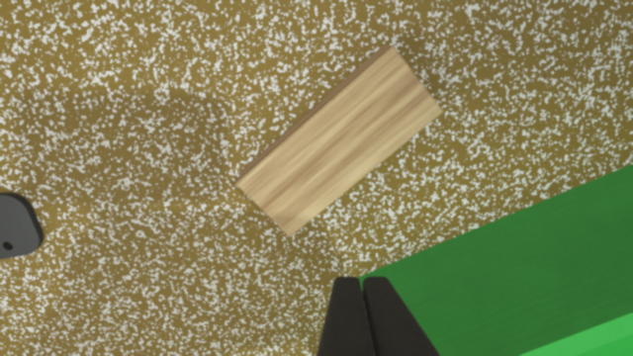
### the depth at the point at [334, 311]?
The camera is 74 mm from the point at [334, 311].

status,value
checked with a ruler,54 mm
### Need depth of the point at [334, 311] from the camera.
Using the given value, 54 mm.

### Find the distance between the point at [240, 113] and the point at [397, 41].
I get 49 mm.

